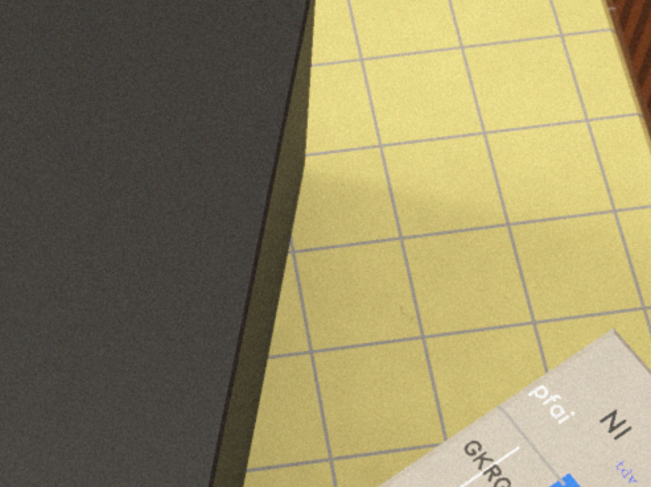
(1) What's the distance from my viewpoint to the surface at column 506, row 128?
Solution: 434 mm
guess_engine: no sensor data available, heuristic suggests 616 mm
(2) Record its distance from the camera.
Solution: 434 mm
